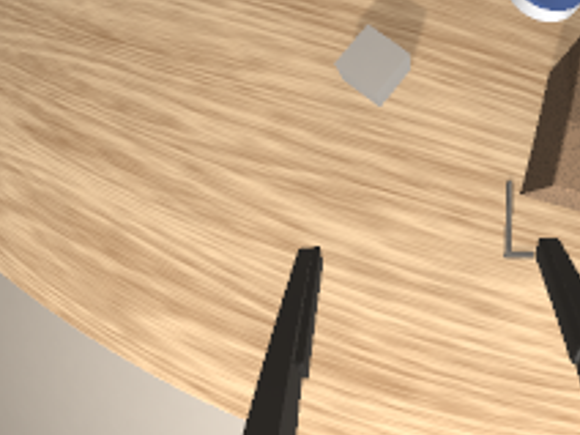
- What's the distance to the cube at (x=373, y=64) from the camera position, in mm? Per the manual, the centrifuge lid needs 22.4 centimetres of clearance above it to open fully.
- The camera is 216 mm from the cube at (x=373, y=64).
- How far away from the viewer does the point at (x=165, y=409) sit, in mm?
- I'd estimate 1247 mm.
